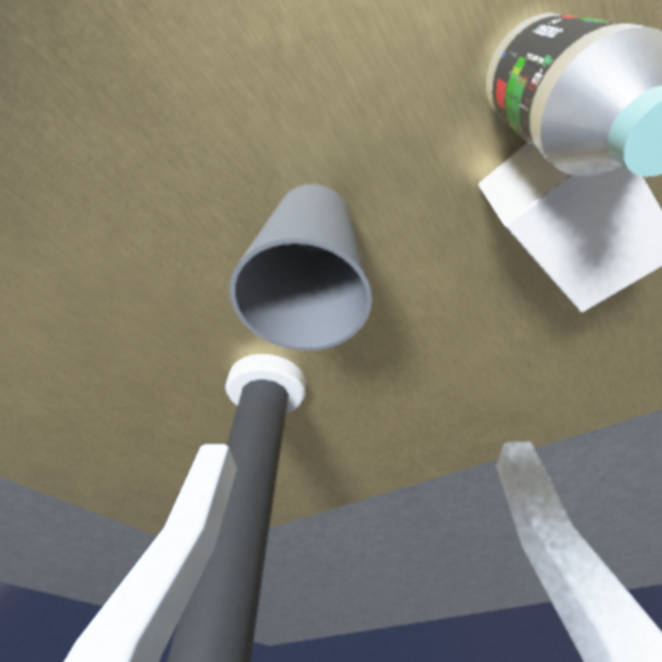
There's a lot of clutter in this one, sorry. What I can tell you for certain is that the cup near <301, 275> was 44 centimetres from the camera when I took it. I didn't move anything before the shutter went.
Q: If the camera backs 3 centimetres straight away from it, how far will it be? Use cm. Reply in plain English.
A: That would be 47 centimetres.
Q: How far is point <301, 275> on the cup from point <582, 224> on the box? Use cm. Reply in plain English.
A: 28.5 centimetres
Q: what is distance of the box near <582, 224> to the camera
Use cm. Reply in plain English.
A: The camera is 33.2 centimetres from the box near <582, 224>.
